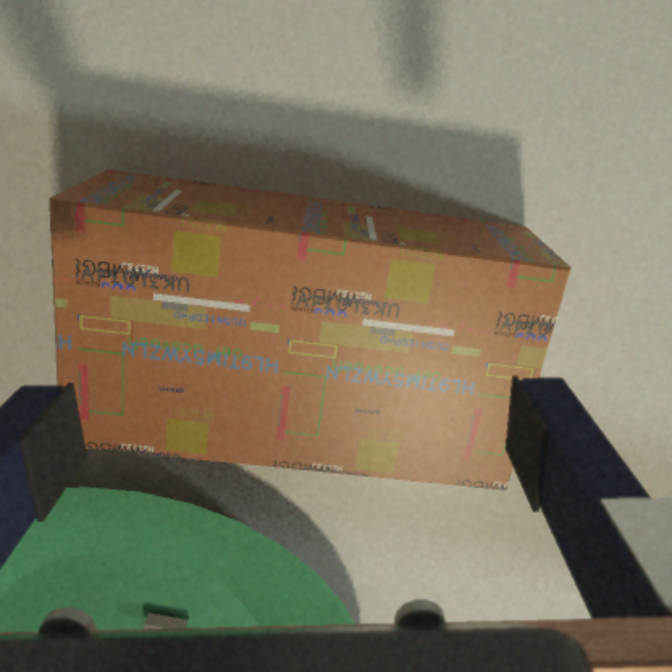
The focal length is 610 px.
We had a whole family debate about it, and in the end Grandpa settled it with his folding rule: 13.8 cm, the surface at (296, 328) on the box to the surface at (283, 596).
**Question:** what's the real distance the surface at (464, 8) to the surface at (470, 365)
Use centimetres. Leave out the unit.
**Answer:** 10.5

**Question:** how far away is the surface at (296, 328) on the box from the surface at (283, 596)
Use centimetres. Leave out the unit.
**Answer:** 13.8

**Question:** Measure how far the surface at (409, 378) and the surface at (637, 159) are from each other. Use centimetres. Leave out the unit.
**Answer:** 10.4

